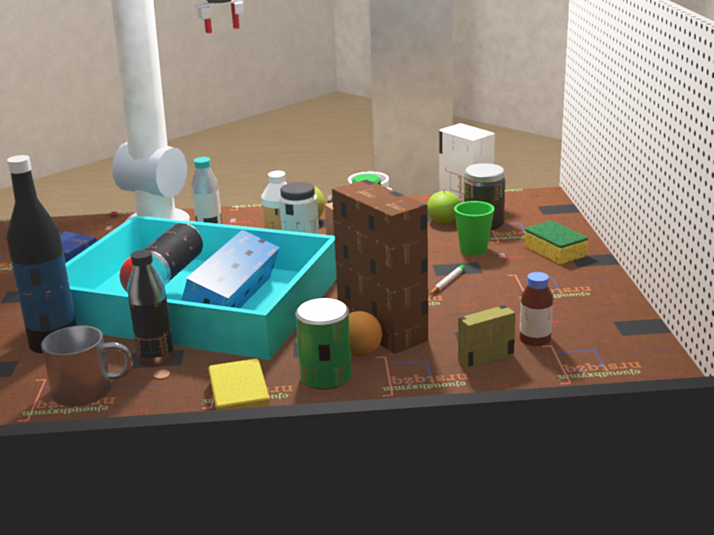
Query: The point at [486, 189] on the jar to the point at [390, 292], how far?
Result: 0.487 meters
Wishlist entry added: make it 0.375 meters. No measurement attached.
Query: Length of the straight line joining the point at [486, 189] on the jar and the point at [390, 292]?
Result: 0.487 meters
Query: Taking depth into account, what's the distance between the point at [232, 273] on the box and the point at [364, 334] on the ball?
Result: 0.273 meters
